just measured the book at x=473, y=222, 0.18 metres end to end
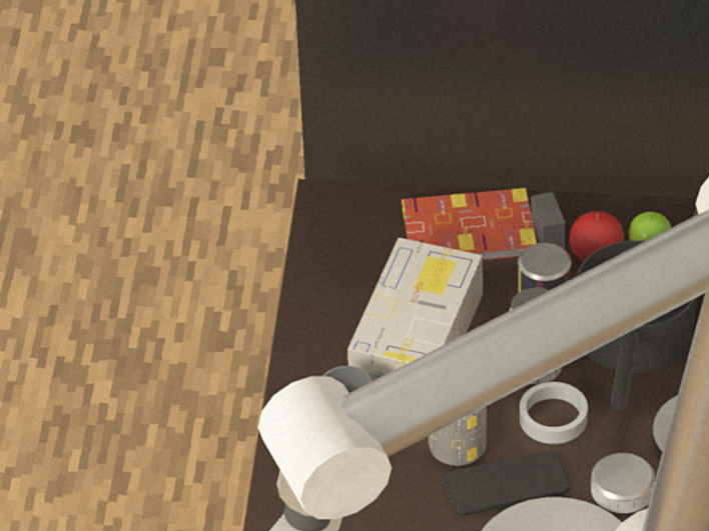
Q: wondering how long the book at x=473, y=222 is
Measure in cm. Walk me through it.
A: Physical size = 18.0 cm (from the question)
So the length is 18.0 cm.
